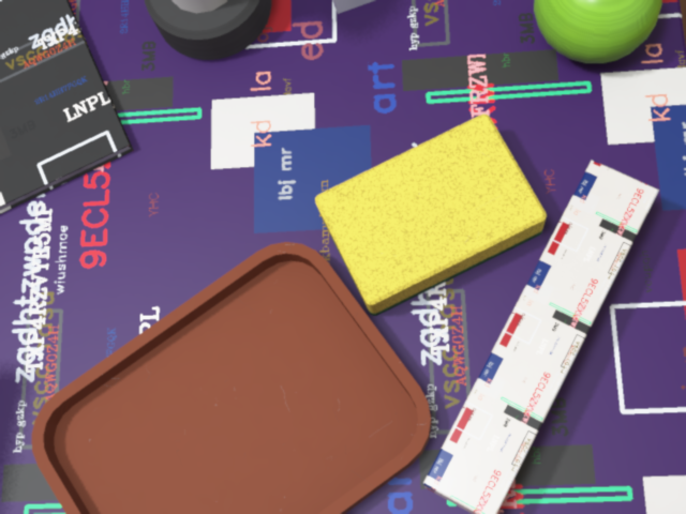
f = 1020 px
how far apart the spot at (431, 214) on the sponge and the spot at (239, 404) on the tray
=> roughly 0.154 m
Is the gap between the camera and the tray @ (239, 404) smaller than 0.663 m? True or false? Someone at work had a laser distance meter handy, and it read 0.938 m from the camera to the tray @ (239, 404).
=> false
